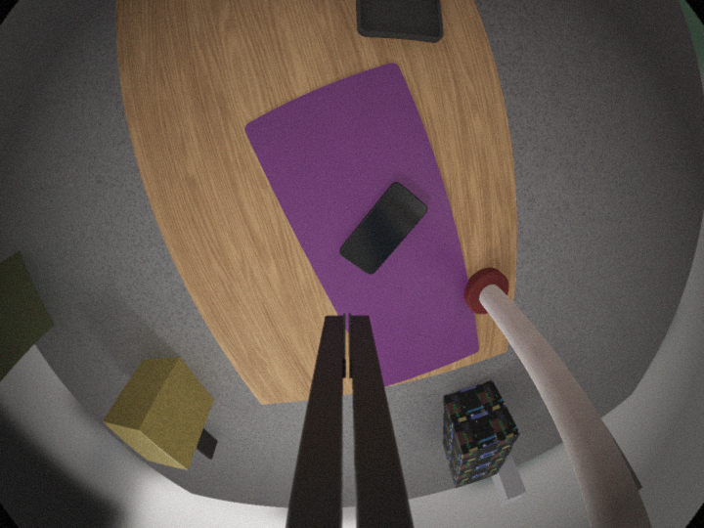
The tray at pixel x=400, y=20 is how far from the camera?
It's 26.2cm away.
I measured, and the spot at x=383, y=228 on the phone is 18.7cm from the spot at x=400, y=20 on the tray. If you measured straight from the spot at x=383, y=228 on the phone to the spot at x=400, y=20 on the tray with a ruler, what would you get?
The stated value is 18.7cm.
